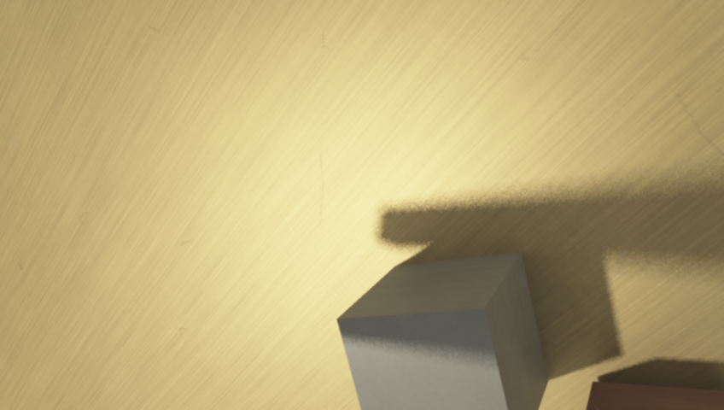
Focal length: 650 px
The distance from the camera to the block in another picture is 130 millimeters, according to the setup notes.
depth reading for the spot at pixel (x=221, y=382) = 174 millimeters
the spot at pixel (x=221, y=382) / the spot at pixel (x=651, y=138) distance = 121 millimeters
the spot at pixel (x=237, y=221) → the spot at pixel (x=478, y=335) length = 72 millimeters
